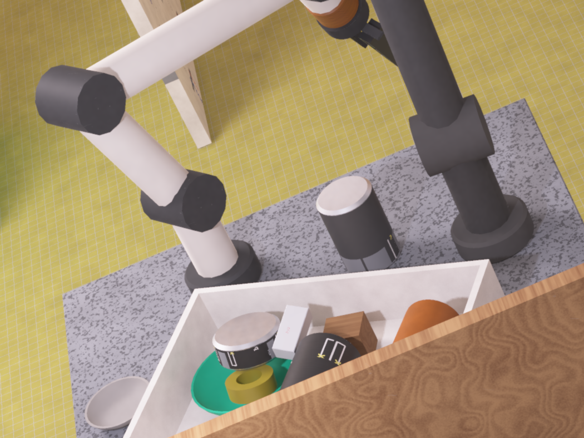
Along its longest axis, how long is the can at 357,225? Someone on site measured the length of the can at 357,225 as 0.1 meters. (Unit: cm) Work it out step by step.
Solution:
Physical size ≈ 10.0 cm, as given
Answer: 10.0 cm
